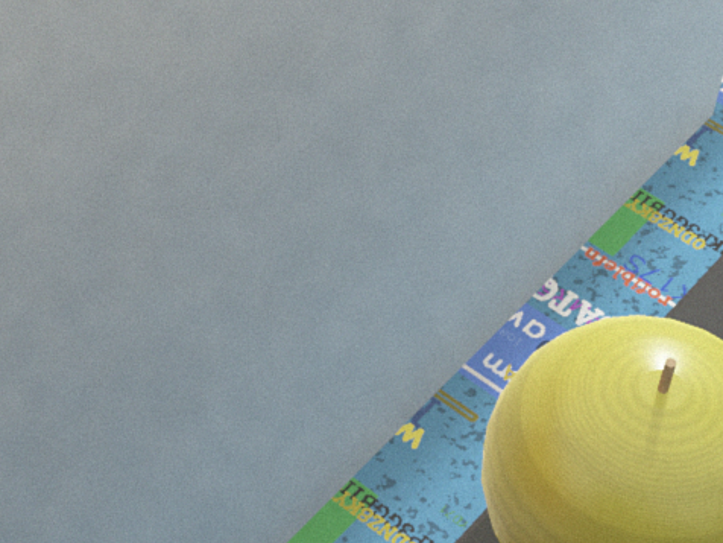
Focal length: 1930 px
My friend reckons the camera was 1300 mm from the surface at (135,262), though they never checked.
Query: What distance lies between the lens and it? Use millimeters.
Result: 1028
